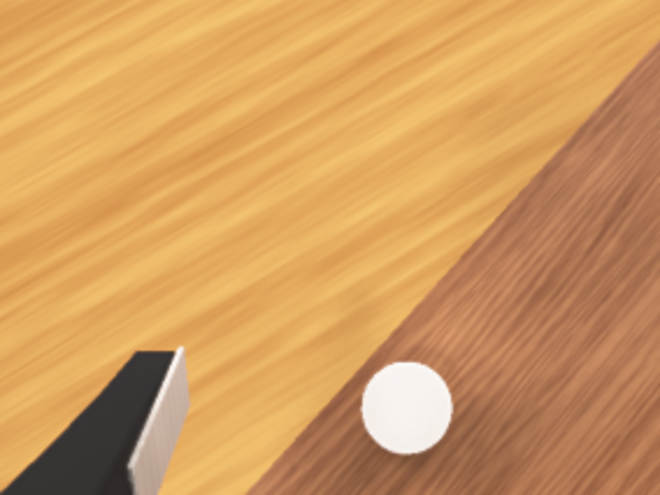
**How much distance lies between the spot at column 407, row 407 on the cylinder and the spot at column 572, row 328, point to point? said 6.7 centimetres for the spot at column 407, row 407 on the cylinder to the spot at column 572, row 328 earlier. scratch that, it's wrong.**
I get 10 centimetres.

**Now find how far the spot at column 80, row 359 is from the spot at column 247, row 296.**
7.1 centimetres or so.

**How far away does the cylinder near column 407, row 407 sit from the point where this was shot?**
Looks like 26.9 centimetres.

